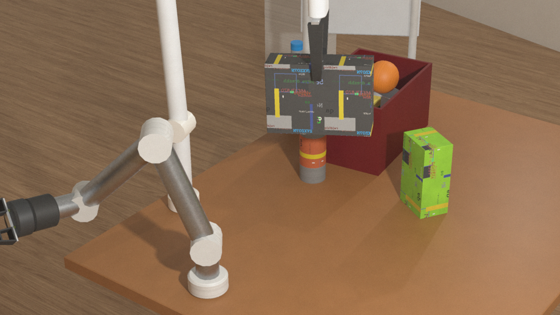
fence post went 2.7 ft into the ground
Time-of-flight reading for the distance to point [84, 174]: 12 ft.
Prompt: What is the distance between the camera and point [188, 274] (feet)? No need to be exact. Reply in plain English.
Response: The distance from the camera to point [188, 274] is 6 ft.

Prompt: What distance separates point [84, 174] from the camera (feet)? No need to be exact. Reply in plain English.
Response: Relative to the camera, point [84, 174] sits at a depth of 12 ft.

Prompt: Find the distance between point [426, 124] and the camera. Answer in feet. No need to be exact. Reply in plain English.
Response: The range from the camera to point [426, 124] is 8 ft.

